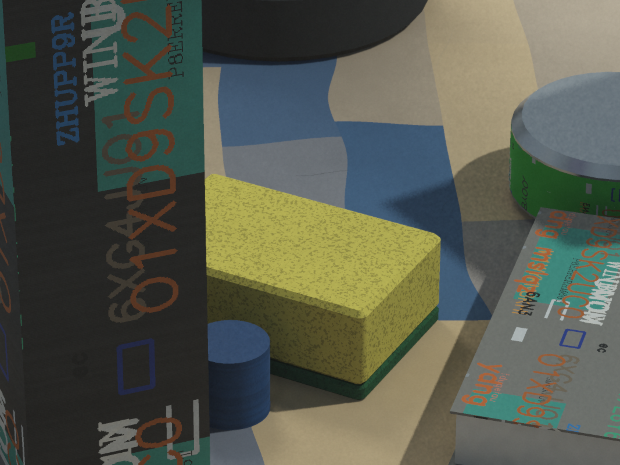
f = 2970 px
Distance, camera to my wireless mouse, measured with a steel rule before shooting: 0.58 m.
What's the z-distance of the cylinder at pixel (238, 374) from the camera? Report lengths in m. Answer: approx. 1.03 m
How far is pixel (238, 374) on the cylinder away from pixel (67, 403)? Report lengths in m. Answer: approx. 0.075 m
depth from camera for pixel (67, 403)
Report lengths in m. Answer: approx. 0.979 m
